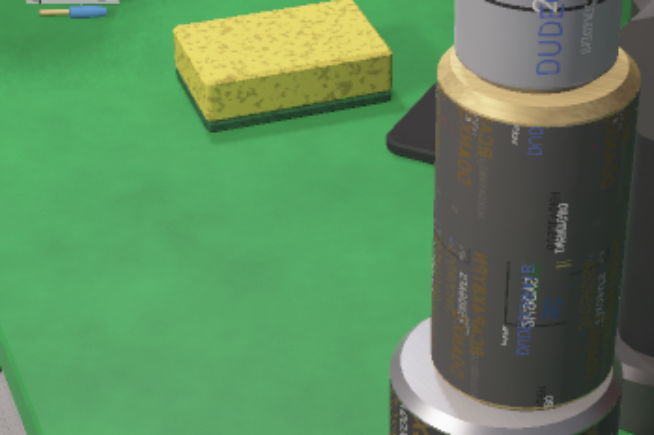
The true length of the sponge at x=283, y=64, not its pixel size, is 12 cm.
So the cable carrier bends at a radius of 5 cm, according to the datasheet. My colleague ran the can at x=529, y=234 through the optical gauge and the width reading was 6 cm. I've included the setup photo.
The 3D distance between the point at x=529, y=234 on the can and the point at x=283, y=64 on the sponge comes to 40 cm.
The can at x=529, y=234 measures 6 cm across.
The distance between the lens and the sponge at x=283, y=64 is 97 cm.
